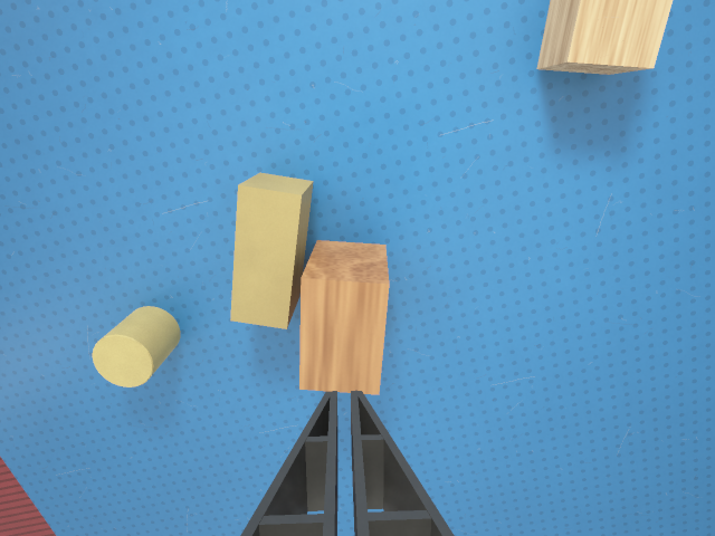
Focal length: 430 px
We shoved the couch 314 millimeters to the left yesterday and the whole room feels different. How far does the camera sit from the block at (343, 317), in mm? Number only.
199

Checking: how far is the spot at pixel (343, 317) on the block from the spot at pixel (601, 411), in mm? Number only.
200

